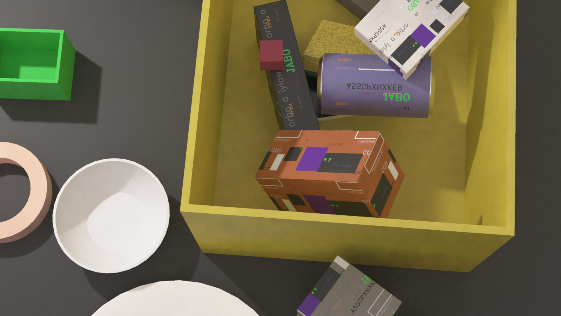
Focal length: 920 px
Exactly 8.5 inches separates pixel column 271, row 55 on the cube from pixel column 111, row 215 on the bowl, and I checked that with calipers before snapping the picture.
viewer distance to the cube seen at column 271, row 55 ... 31.2 inches.
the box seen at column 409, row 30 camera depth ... 29.8 inches.
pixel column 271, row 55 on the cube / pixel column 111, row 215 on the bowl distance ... 8.5 inches.
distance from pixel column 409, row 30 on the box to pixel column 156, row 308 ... 13.1 inches.
